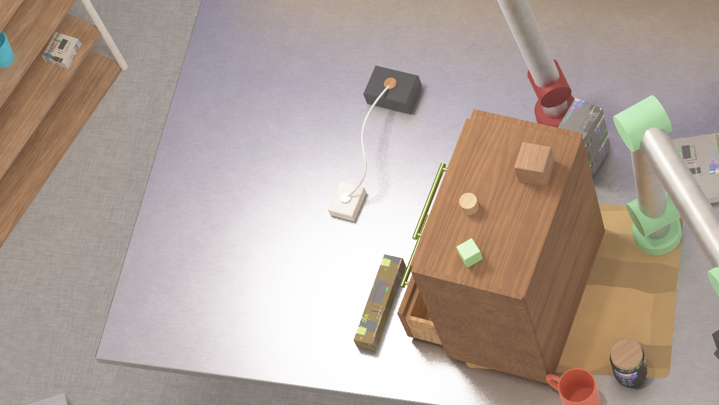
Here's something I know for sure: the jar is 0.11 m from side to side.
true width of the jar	0.11 m
